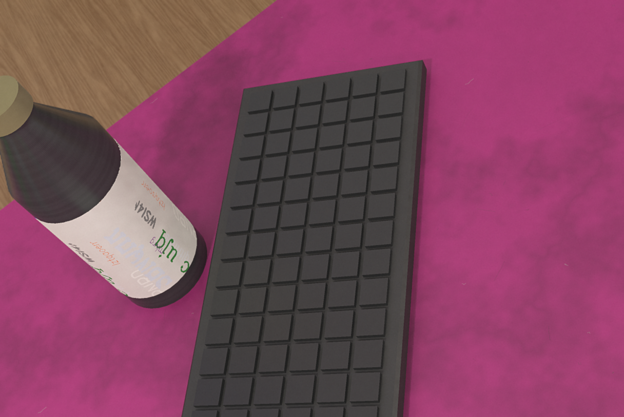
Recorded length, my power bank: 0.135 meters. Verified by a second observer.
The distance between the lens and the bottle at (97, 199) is 0.537 meters.
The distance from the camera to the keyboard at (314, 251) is 0.582 meters.
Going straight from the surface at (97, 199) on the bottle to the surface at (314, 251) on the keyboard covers 0.131 meters.
